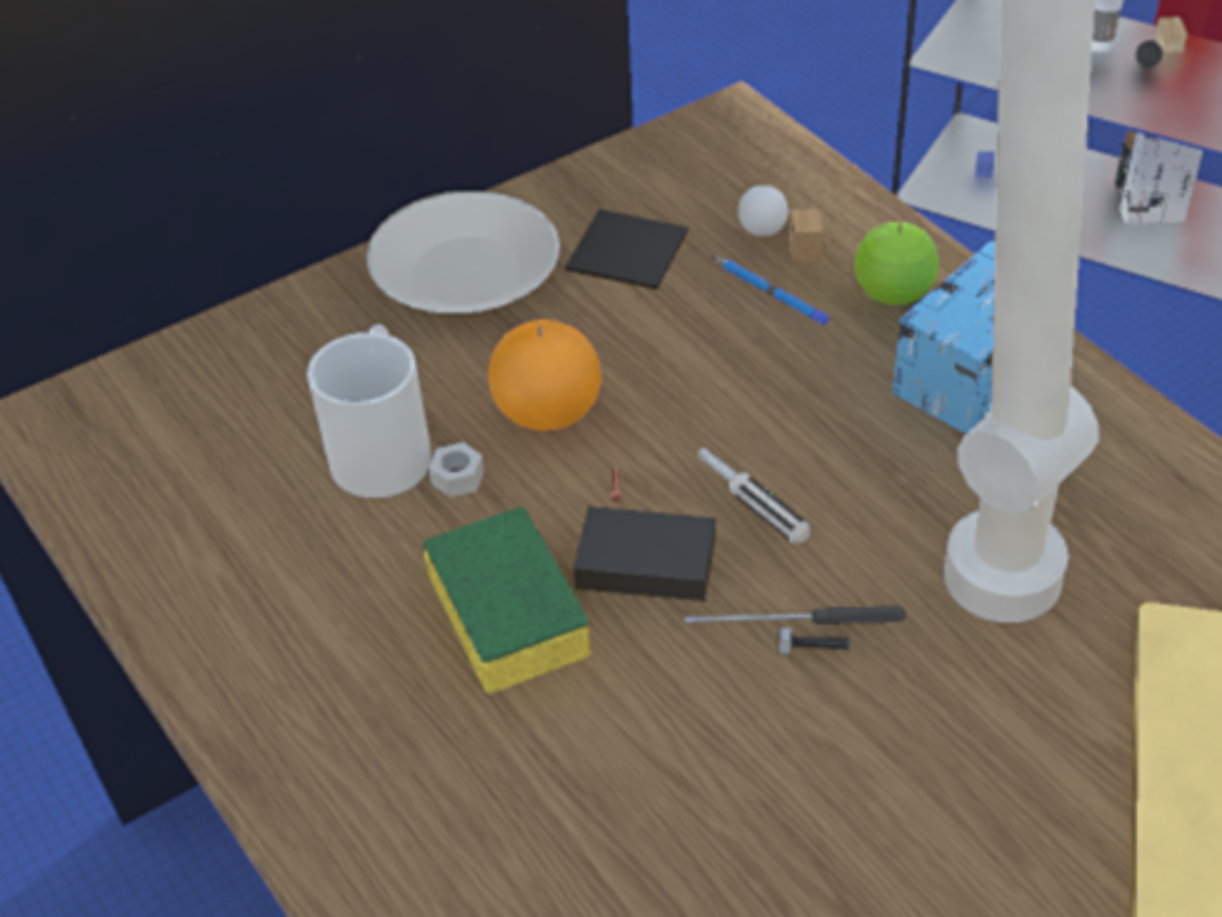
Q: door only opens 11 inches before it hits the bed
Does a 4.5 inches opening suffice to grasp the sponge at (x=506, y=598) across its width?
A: yes
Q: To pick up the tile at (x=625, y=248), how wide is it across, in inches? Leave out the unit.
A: 2.9
